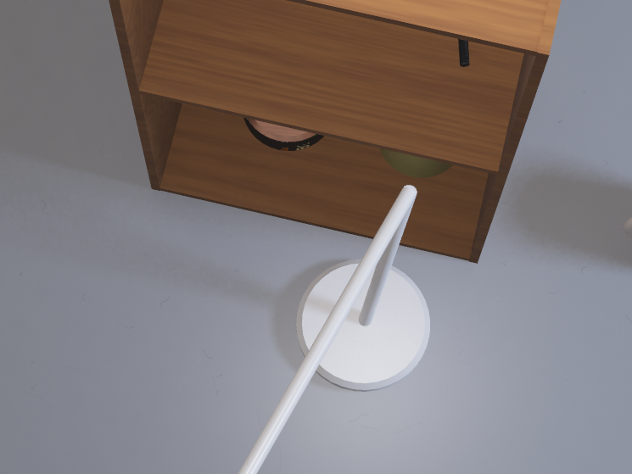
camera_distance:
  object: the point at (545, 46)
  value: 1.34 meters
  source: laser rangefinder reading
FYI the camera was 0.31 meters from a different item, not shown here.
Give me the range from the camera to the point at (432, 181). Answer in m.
1.87 meters
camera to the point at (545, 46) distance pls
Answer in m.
1.34 meters
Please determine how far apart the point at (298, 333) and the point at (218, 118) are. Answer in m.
0.21 meters
